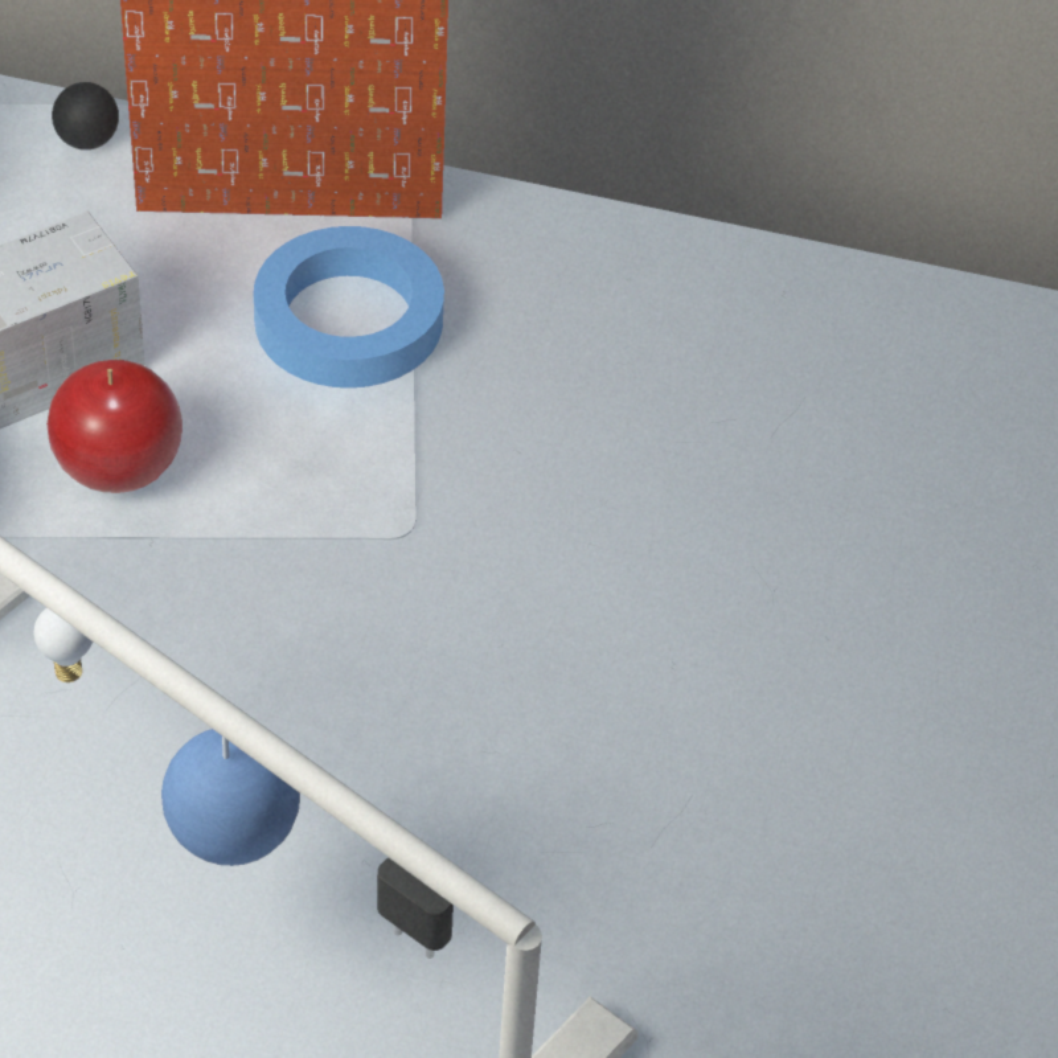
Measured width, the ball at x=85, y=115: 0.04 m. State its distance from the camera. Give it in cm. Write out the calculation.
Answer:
Physical size ≈ 4.0 cm (from the question)
Edge pixels: (52, 116), (118, 116)
Size in the image = 118 - 52 = 66 px
Focal length ≈ 2930 px
Distance from the camera = focal length * physical size / size in the image = 2930 * 4.0 / 66 = 177.6 cm
